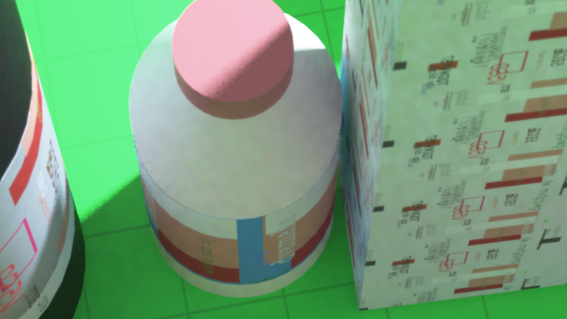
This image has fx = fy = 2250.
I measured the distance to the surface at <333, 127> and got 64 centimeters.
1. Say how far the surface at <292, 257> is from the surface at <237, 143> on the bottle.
9.5 centimeters
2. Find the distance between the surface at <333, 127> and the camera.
64 centimeters
